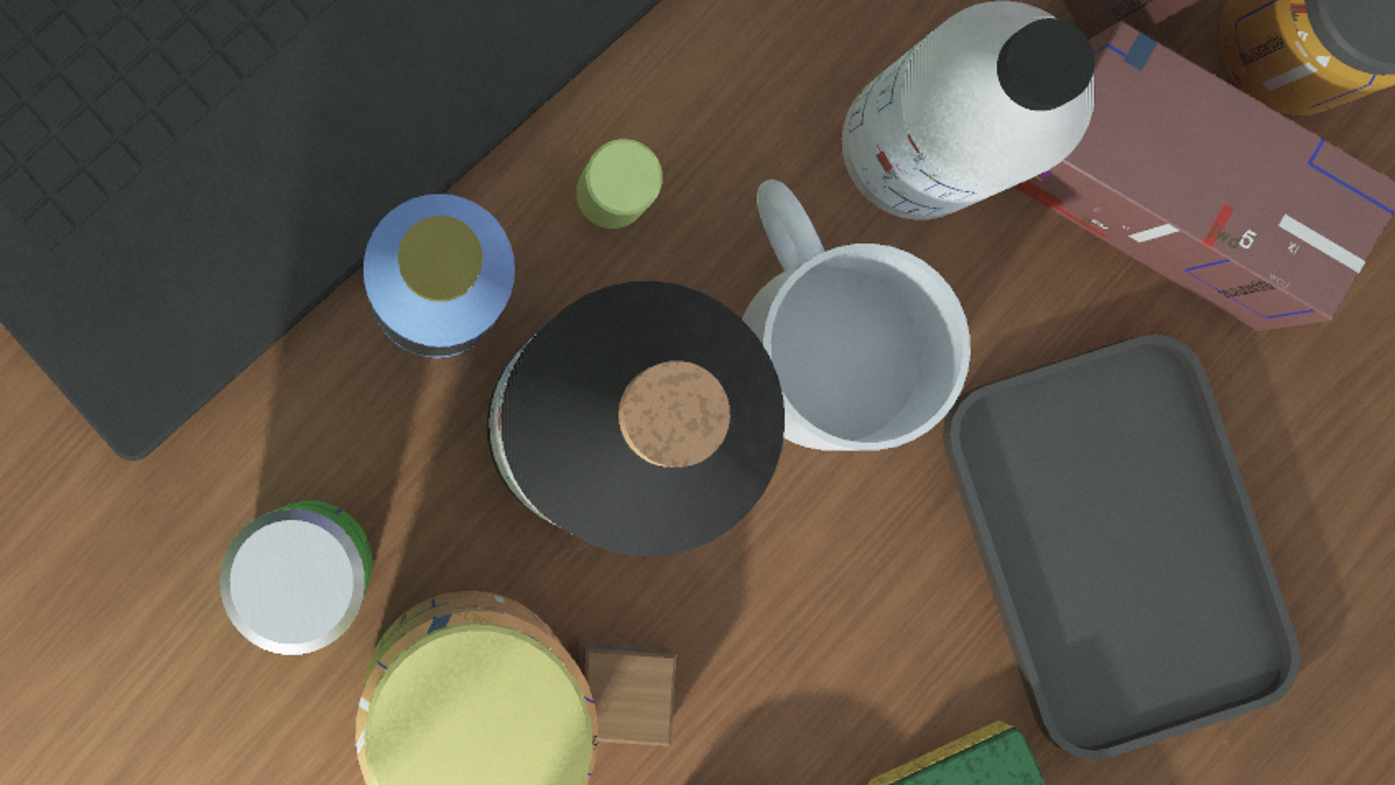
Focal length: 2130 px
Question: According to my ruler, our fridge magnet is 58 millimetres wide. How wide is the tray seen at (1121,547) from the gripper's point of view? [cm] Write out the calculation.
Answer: Distance ≈ 89.9 cm
Endpoints: (992, 590), (1249, 504)
Apparent span = √((1249 - 992)² + (590 - 504)²) = 271 px
Actual span = distance · apparent span / focal length = 89.9 · 271 / 2130 = 11.4 cm
